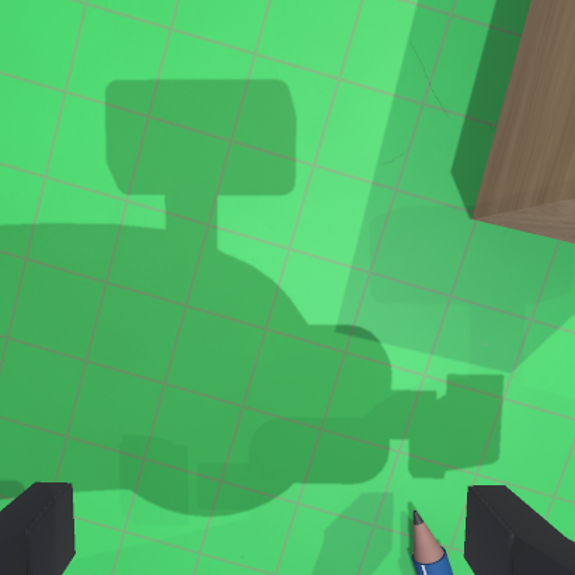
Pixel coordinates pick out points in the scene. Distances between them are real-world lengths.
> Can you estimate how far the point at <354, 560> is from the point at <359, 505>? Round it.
2 cm
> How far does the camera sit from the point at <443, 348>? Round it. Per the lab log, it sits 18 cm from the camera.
18 cm
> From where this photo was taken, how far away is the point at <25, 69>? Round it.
17 cm
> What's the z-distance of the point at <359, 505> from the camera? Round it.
18 cm
